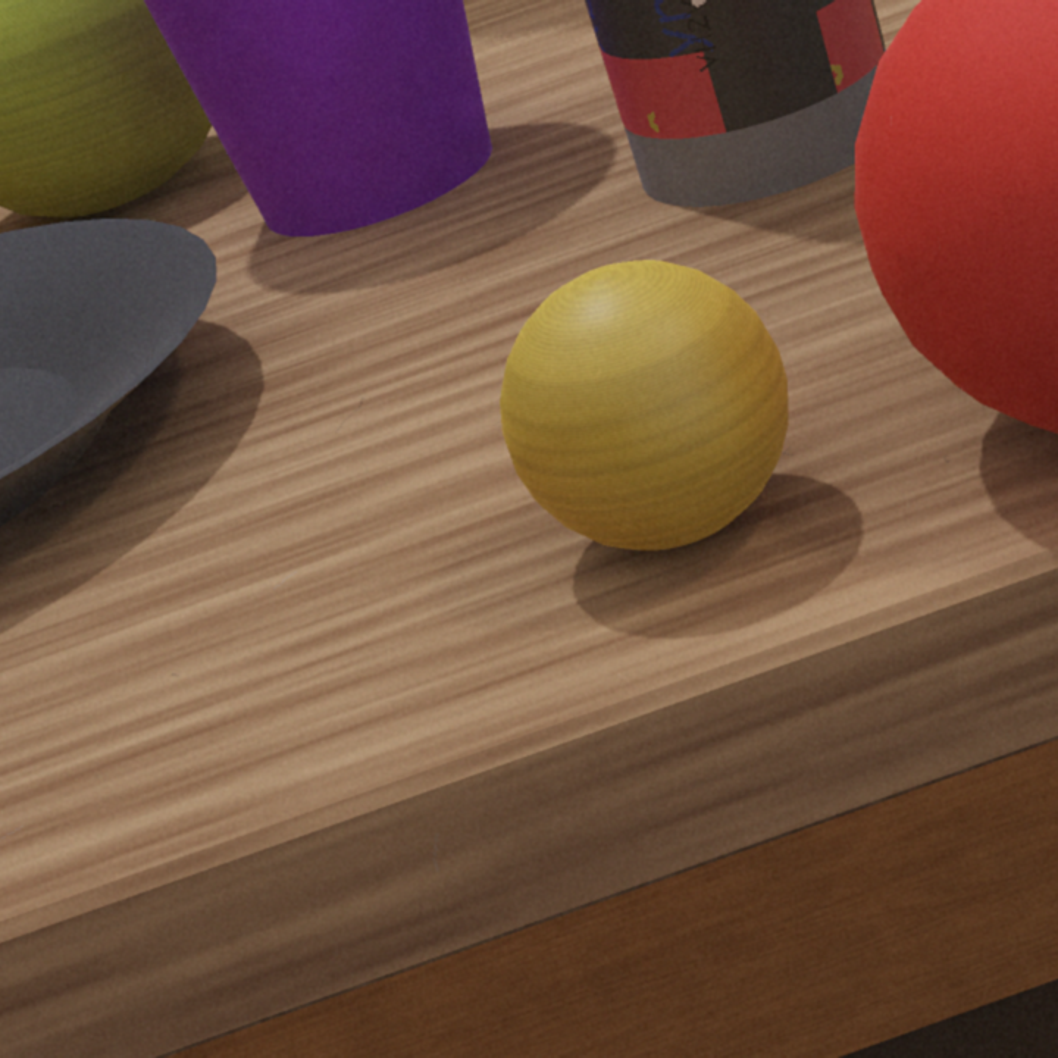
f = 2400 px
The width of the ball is 4.2cm.
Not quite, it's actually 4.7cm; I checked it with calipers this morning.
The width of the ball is 4.7cm.
